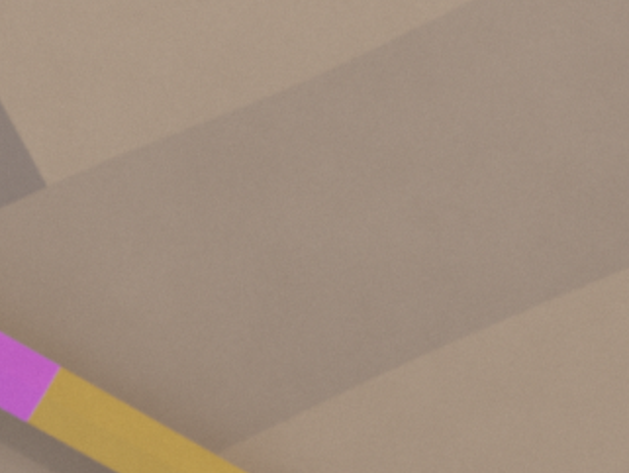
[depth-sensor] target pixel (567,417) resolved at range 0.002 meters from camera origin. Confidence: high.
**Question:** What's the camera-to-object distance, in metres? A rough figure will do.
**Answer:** I think there's been a mix-up: it looks like 0.13 meters, not 0.002 meters.

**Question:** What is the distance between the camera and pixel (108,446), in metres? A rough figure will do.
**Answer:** Somewhere near 0.12 meters.

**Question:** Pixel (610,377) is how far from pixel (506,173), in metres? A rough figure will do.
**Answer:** approx 0.03 meters

